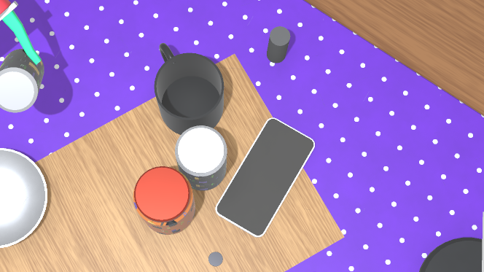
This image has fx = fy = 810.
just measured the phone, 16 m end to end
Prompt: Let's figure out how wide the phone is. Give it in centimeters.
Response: 7.6 centimetres.

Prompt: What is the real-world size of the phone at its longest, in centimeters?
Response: It looks closer to 15.9 centimetres, so I'd double-check that 16 m.

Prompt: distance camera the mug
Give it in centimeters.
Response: 115.7 centimetres.

